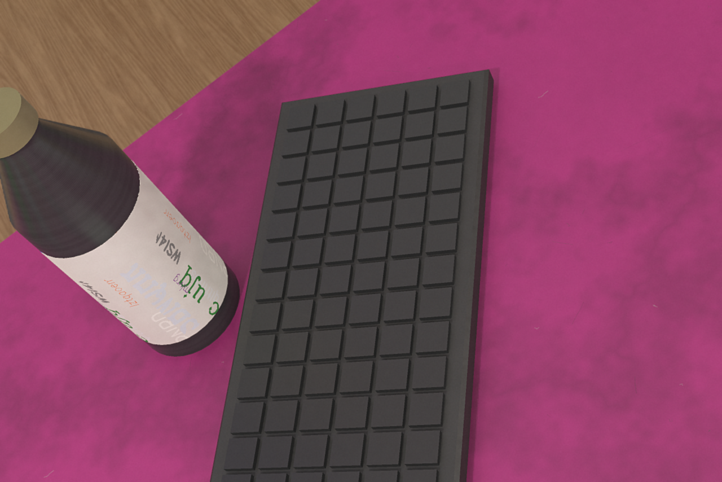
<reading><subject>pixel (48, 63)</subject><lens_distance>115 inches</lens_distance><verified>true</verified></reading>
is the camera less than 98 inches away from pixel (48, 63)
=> no
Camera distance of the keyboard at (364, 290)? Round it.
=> 28 inches
